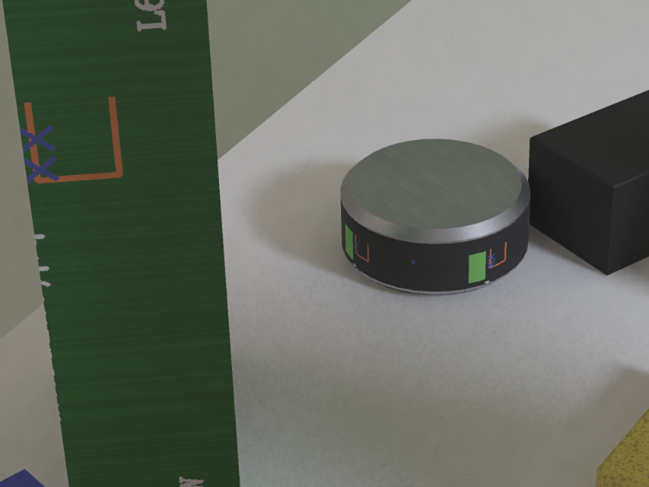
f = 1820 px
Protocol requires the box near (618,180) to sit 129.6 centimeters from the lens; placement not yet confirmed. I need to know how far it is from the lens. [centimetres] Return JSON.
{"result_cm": 78.8}
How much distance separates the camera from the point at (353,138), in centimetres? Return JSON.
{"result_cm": 91.8}
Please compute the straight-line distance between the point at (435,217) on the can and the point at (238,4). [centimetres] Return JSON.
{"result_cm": 237.3}
